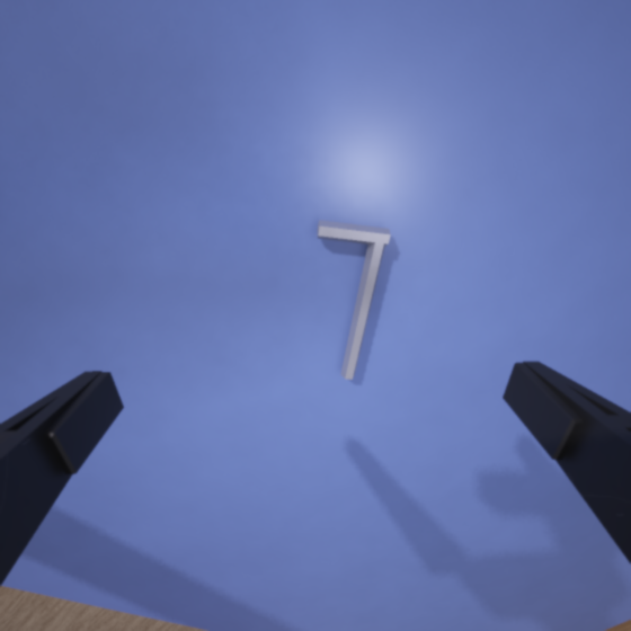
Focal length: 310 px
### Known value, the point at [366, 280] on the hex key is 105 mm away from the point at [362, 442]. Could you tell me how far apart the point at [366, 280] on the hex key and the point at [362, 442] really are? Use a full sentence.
The 3D distance between the point at [366, 280] on the hex key and the point at [362, 442] comes to 105 mm.

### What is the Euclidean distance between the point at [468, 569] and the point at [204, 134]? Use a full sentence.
A string stretched from the point at [468, 569] to the point at [204, 134] would measure 365 mm.

